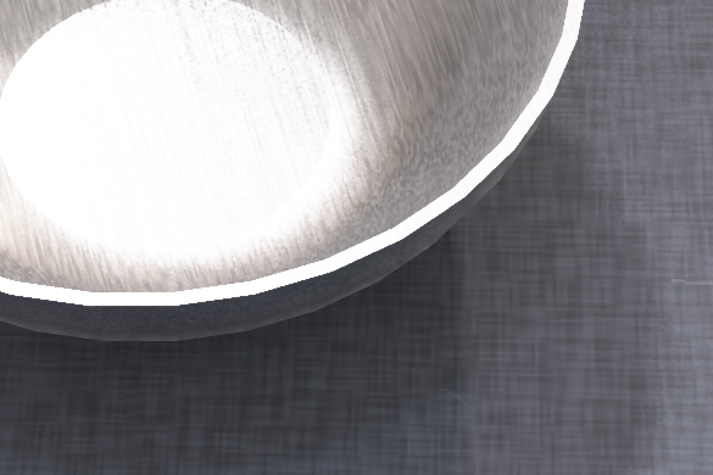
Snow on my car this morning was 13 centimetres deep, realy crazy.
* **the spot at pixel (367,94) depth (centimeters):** 76
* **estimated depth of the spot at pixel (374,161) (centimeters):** 75
